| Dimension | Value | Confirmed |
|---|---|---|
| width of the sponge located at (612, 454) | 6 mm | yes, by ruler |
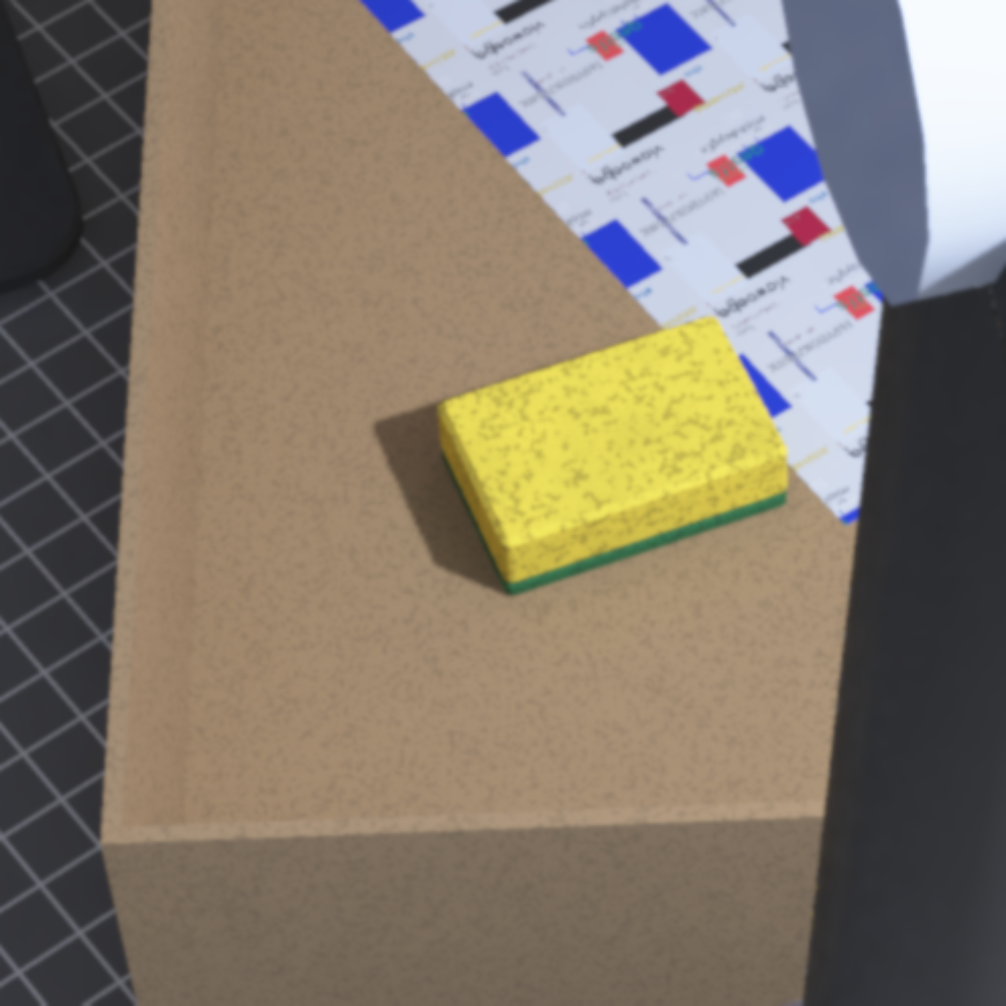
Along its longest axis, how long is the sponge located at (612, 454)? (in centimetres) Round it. 9 cm
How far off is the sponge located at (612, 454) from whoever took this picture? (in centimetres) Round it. 118 cm
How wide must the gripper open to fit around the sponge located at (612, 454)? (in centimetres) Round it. That 6 mm doesn't fit this picture. I'd estimate 6 cm.
